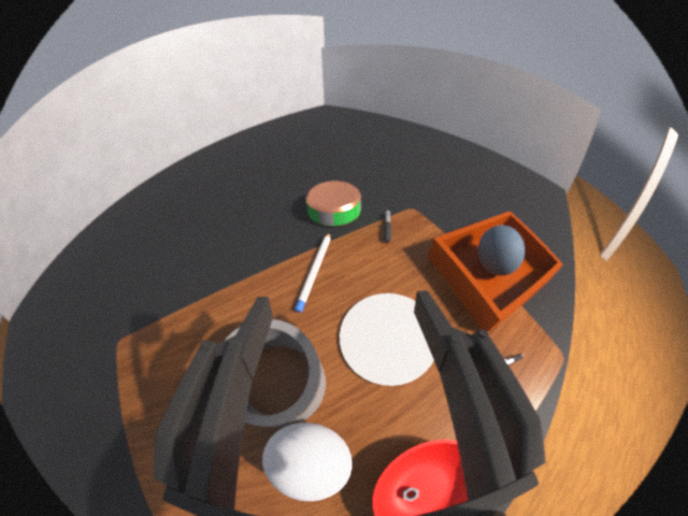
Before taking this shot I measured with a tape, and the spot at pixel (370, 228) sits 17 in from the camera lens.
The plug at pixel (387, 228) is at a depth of 16.2 in.
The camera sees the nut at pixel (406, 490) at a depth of 5.9 in.
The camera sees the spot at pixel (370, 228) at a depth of 17 in.
